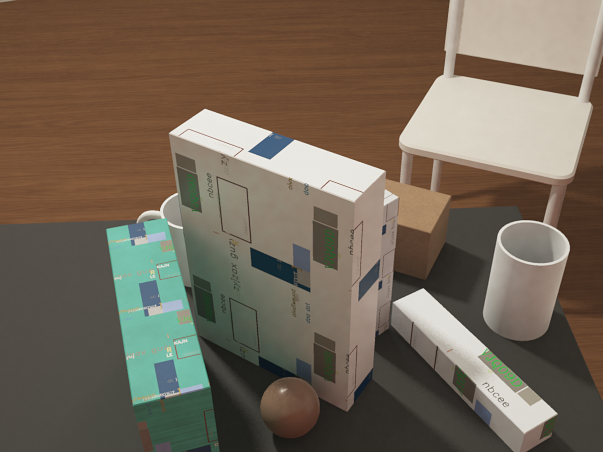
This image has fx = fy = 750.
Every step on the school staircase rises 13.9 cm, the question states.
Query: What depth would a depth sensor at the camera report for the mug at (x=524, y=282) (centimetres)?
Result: 76.4 cm
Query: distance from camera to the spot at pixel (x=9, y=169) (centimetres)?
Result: 266.3 cm
